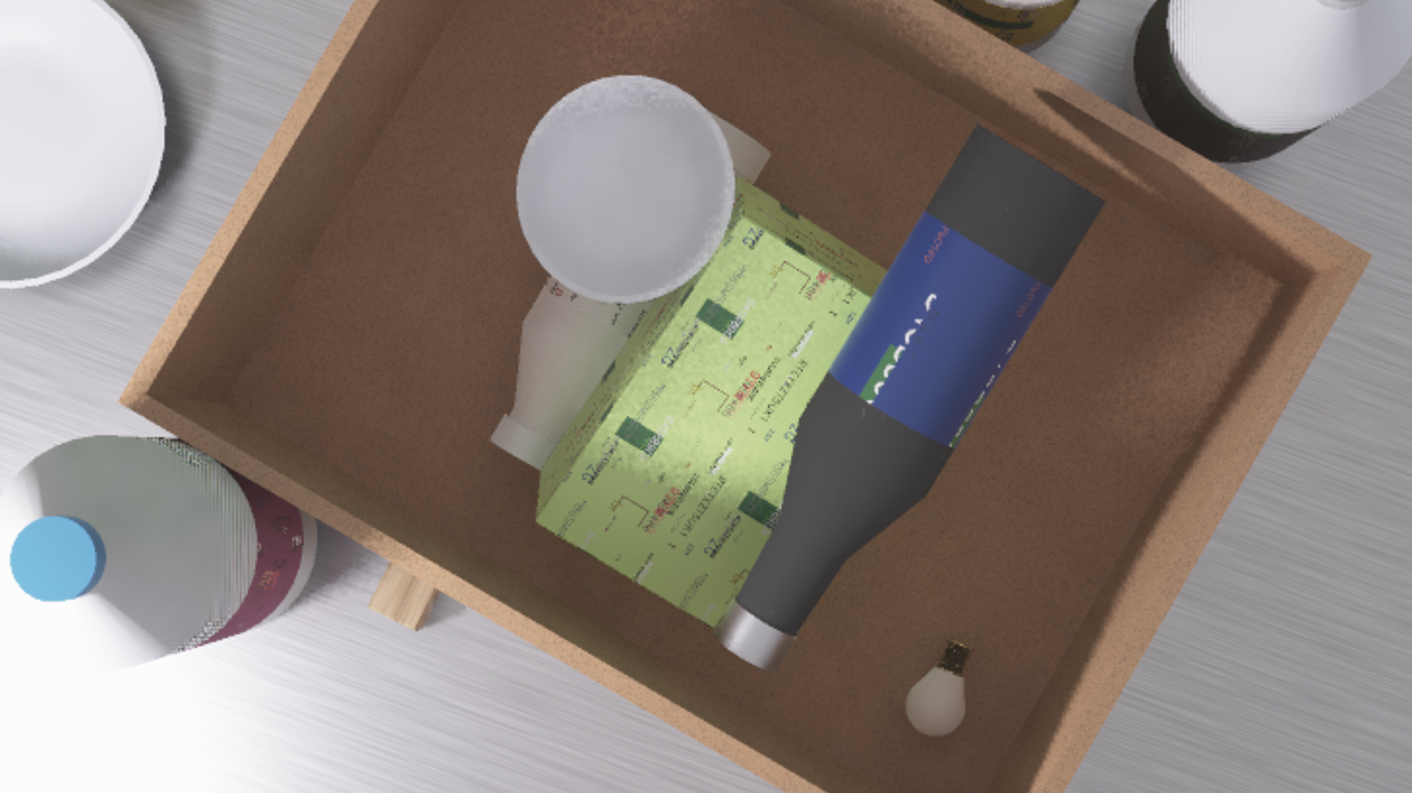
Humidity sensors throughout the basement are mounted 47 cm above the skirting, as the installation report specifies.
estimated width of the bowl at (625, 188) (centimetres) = 9.2
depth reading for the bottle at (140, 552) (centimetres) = 107.8
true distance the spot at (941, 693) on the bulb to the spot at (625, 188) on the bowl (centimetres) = 26.6
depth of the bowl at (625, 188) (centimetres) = 125.6
